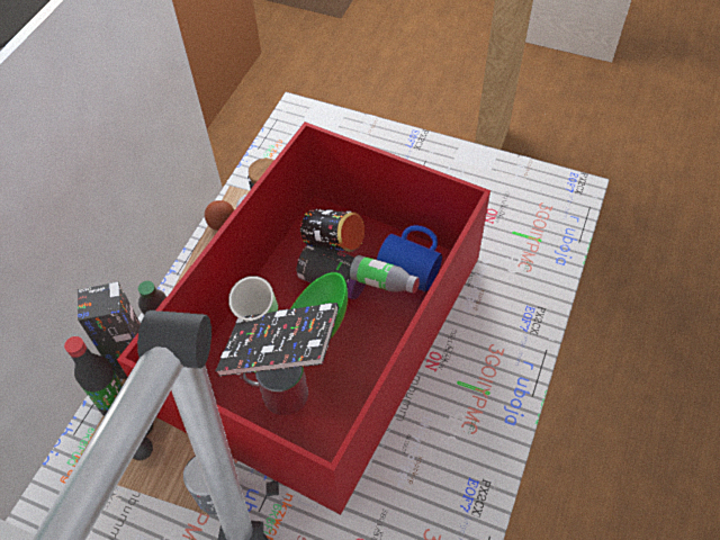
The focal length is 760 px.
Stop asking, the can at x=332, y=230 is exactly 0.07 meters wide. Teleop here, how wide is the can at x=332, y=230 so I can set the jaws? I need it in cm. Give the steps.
Actual size = 7.0 cm (given)
No estimate is needed, so the answer is 7.0 cm.
